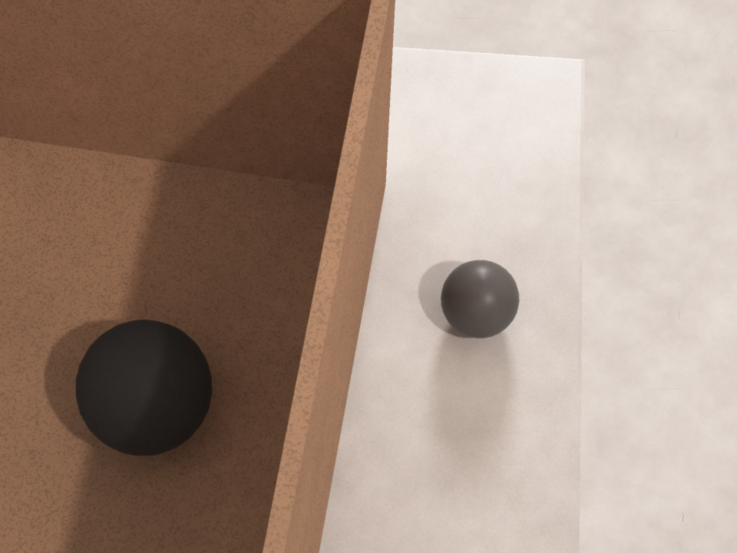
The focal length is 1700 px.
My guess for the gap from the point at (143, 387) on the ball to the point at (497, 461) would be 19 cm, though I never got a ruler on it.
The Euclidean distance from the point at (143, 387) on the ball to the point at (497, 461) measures 15.8 cm.
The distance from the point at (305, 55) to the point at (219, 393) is 15.3 cm.
